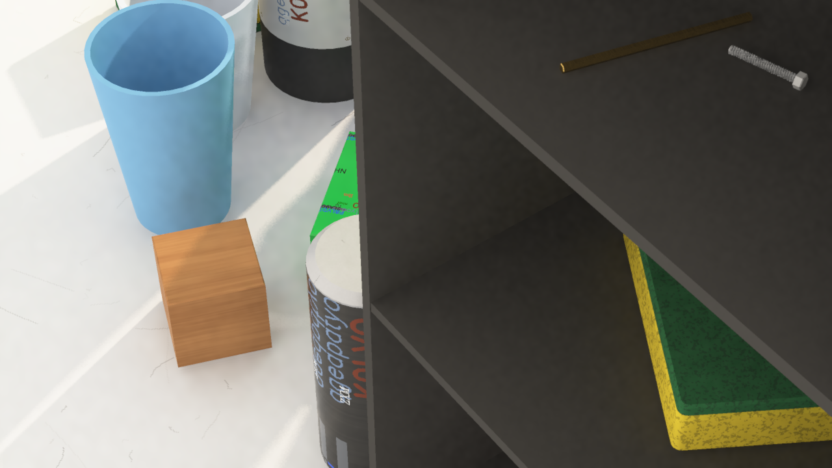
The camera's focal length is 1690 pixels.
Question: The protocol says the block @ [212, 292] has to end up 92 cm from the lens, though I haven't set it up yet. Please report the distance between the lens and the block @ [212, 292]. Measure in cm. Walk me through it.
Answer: Physical size ≈ 4.8 cm
Opposite edges: (163, 302), (264, 281)
Size in the image = √((264 − 163)² + (302 − 281)²) = 103 px
Depth = focal length × physical size ÷ size in the image = 1690 × 4.8 ÷ 103 = 78.8 cm
